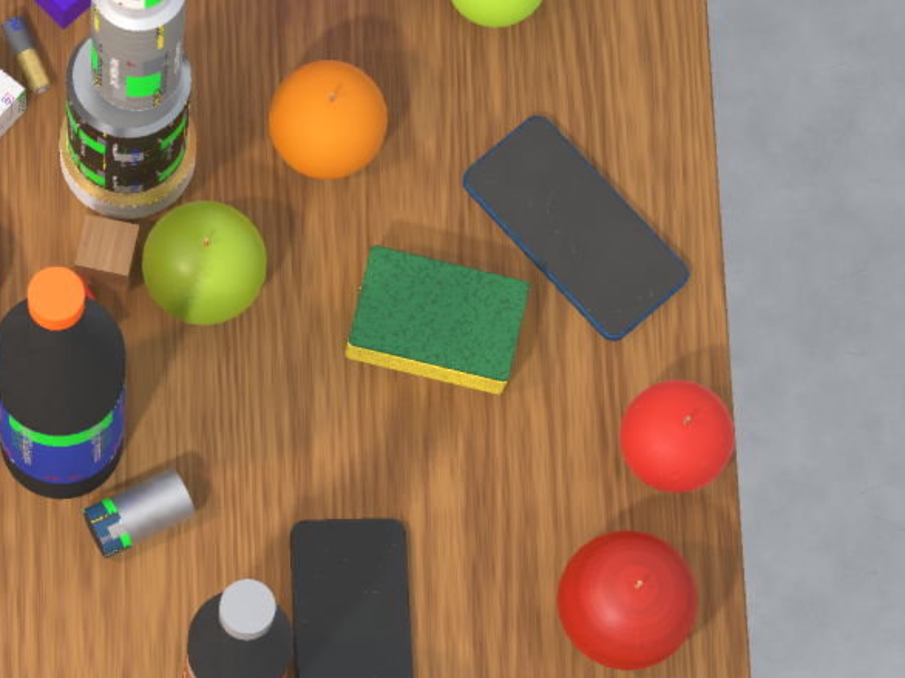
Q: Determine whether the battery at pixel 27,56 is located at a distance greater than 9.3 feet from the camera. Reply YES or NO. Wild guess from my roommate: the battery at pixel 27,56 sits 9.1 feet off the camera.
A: NO
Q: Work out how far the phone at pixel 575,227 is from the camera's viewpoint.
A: The phone at pixel 575,227 sits about 7 feet away.
